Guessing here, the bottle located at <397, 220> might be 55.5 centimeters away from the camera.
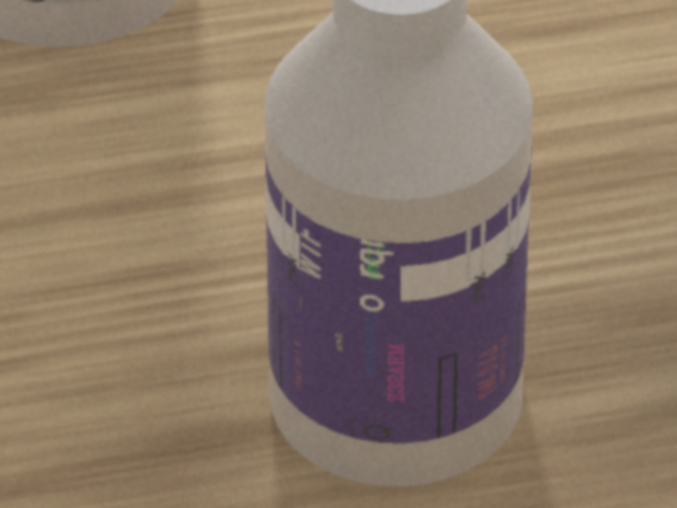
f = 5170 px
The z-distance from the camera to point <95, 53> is 132.5 centimeters.
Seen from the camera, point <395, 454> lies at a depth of 121.3 centimeters.
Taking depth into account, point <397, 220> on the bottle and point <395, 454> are 7.8 centimeters apart.
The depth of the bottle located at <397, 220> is 115.8 centimeters.
